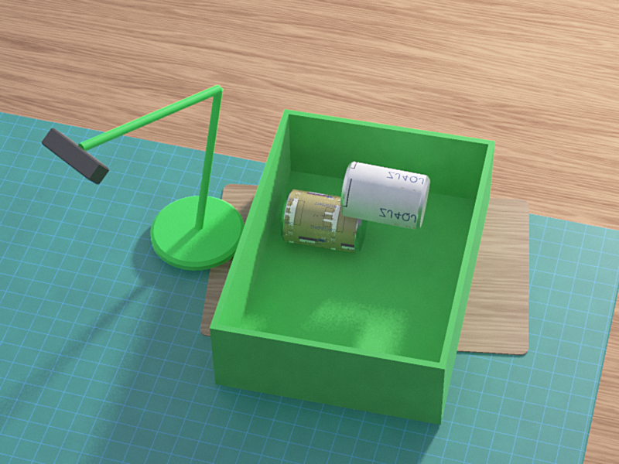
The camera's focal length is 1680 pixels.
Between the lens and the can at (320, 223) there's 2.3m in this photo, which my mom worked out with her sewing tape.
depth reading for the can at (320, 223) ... 2.3m
